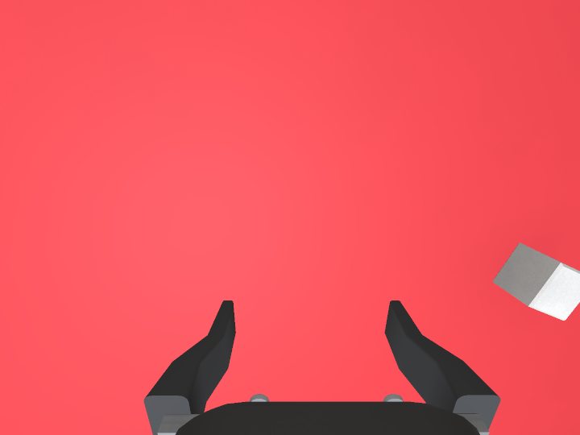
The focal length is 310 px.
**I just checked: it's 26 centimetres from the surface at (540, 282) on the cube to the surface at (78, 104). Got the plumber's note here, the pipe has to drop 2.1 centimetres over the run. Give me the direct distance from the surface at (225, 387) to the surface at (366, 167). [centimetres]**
16.9

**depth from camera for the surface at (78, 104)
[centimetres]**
14.2

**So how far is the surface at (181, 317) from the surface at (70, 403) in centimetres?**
9.2

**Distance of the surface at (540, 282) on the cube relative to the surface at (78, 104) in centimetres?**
26

